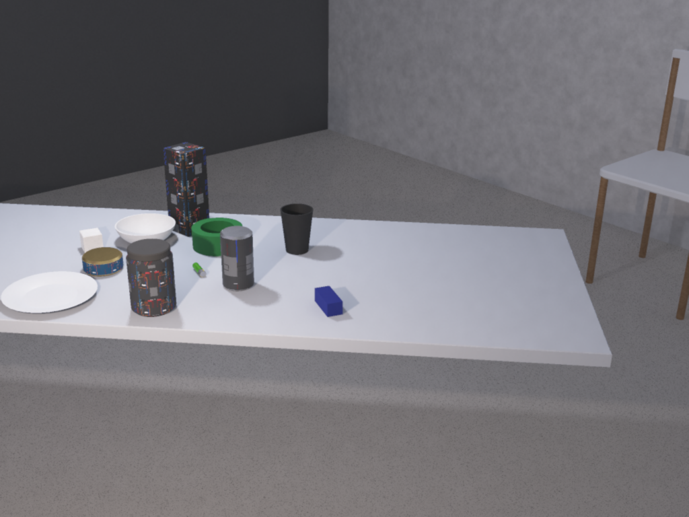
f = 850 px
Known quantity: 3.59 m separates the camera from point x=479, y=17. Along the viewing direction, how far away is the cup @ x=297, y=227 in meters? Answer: 1.64 m
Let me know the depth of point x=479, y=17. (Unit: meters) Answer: 3.59 m
